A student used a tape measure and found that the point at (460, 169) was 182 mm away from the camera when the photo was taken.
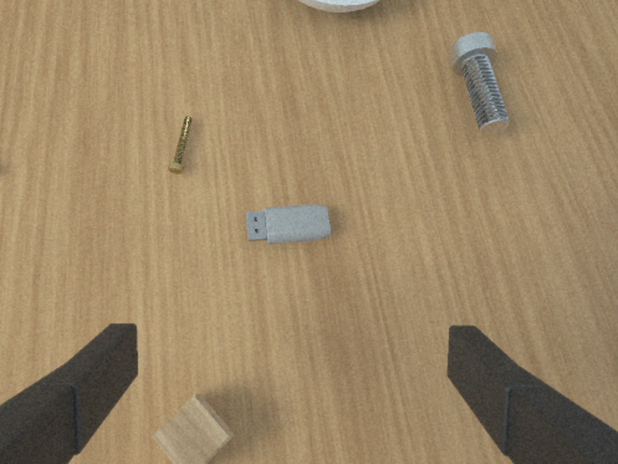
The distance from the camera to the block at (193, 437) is 123 mm.
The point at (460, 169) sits 182 mm from the camera.
